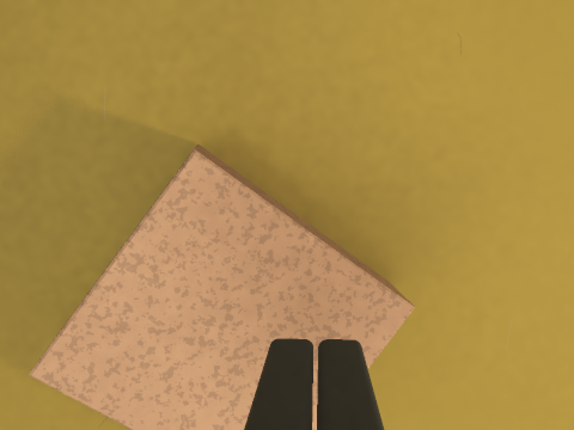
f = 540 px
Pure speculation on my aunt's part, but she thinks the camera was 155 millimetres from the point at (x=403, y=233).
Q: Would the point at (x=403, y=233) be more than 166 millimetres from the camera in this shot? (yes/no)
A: Yes
